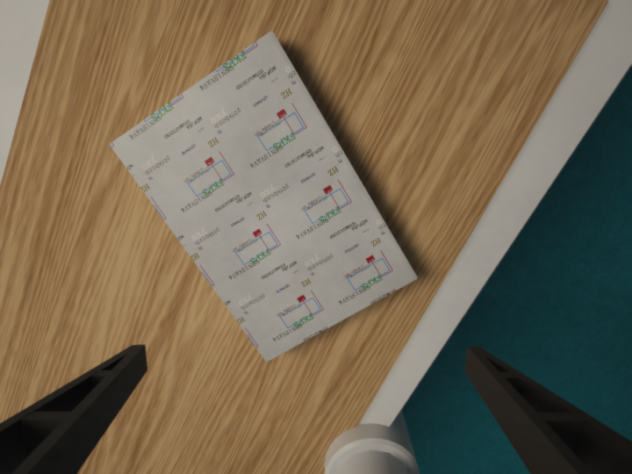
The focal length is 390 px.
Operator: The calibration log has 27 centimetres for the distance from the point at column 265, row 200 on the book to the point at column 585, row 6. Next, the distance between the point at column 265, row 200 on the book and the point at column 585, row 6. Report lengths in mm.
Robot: 270
